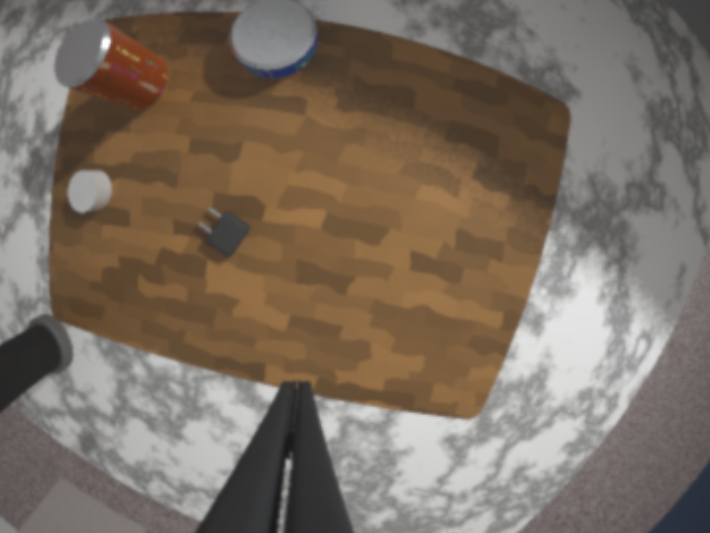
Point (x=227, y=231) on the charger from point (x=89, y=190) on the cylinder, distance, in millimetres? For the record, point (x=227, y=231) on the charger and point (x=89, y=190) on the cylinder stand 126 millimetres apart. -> 126 millimetres.
